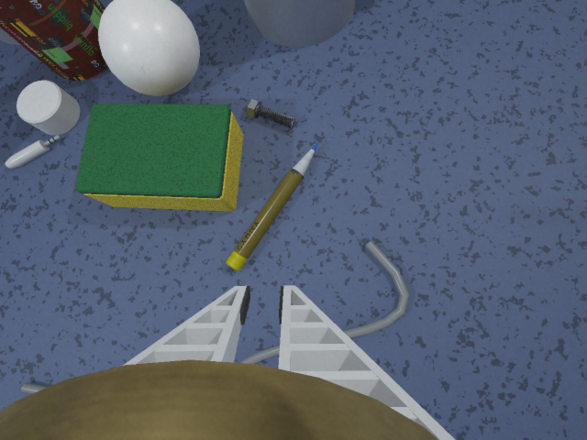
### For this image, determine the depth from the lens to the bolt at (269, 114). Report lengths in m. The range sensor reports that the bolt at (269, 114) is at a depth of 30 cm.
0.3

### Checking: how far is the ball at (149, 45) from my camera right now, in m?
0.258

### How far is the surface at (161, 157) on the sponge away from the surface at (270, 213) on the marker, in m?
0.093

